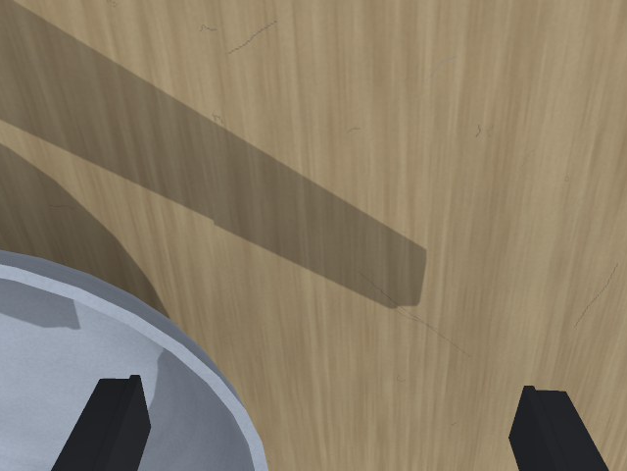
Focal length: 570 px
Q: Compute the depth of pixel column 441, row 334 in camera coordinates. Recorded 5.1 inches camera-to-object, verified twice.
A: 5.1 inches
